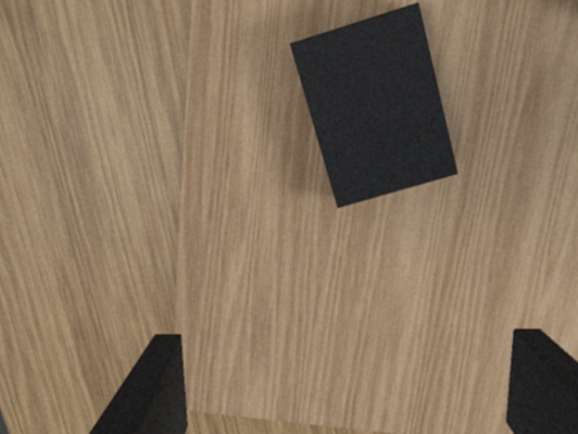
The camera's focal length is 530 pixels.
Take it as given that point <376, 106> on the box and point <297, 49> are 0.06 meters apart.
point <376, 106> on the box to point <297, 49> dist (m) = 0.06
